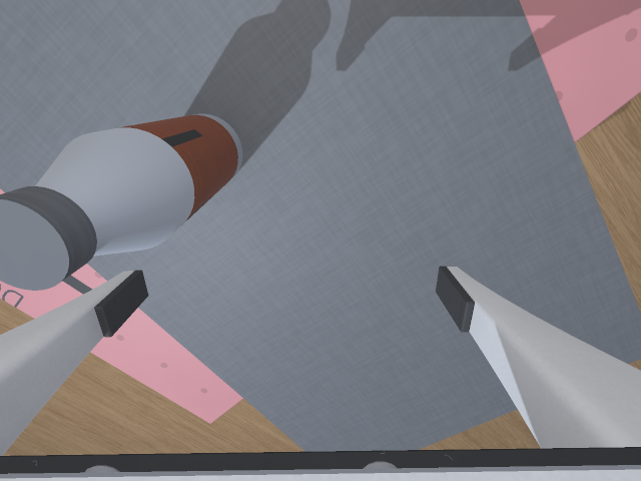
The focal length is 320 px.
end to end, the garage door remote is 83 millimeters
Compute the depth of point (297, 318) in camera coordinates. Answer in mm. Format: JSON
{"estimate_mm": 316}
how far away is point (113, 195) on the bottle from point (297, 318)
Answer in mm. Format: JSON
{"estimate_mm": 227}
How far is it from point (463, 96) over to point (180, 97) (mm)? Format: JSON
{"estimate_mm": 204}
